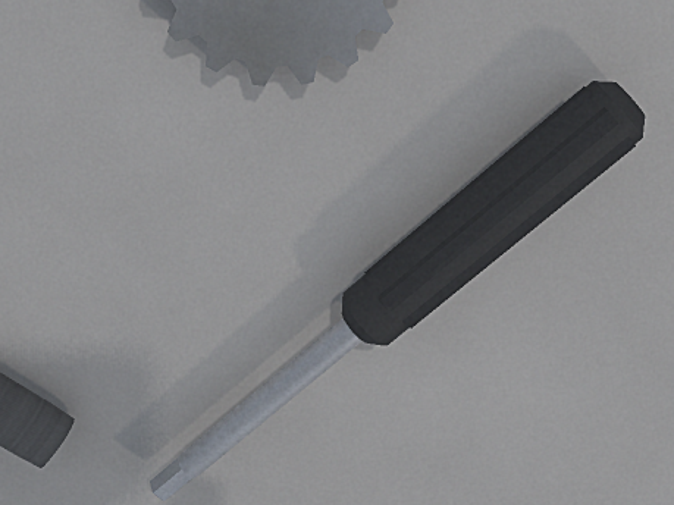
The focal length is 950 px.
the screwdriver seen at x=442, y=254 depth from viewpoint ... 19.2 cm
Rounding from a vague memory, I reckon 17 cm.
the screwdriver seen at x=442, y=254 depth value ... 19.2 cm
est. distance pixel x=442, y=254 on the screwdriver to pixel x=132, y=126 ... 6.8 cm
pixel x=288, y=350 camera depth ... 21.7 cm
